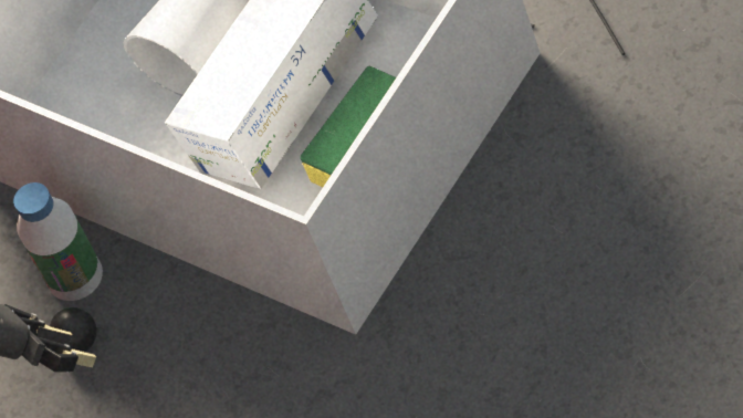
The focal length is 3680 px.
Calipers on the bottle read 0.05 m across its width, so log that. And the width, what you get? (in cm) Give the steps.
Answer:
Real span = 5.0 cm (as stated)
So the width is 5.0 cm.
